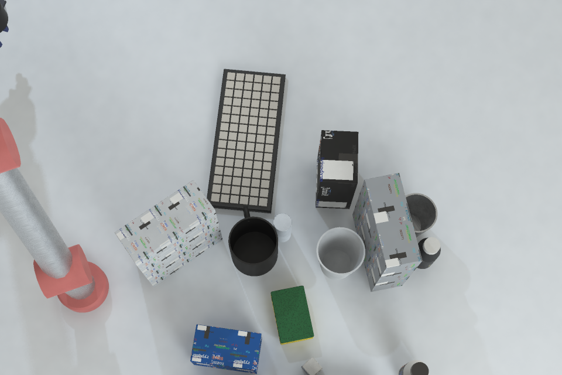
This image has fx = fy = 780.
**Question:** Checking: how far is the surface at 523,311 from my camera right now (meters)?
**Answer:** 1.5 meters

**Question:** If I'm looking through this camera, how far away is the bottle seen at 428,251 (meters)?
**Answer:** 1.43 meters

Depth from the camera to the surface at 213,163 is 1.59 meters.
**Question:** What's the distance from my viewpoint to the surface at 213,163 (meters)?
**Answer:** 1.59 meters

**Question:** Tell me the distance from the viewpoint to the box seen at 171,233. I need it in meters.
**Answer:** 1.34 meters

